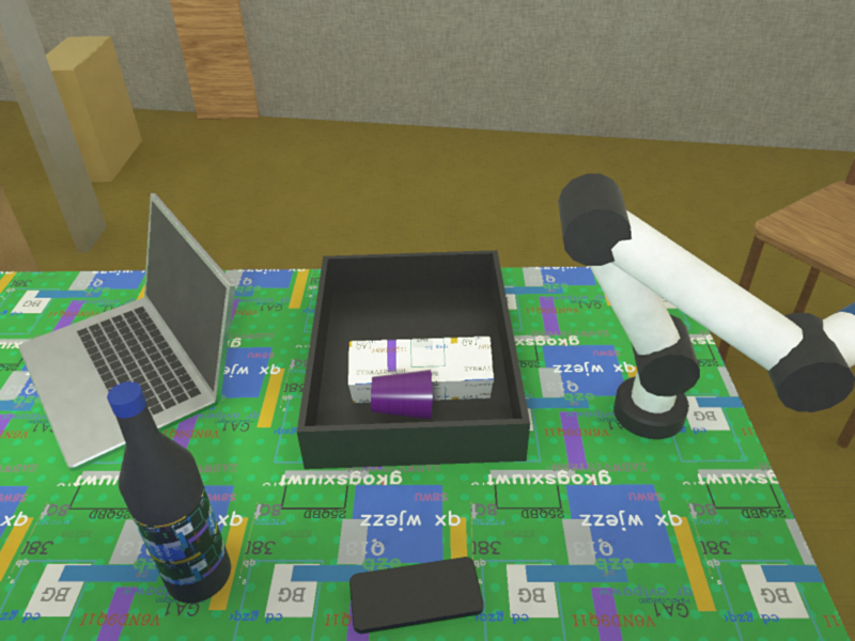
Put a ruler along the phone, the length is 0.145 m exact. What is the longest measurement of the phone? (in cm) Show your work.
Physical span ≈ 14.5 cm (given)
No estimate is needed, so the answer is 14.5 cm.
